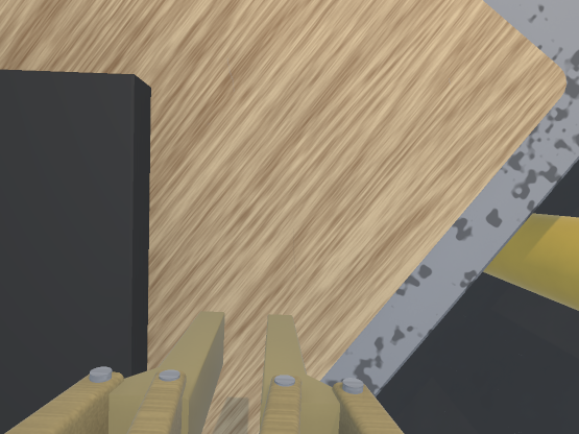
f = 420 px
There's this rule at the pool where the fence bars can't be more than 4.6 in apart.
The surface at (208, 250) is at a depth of 7 in.
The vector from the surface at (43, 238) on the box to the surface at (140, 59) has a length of 3.2 in.
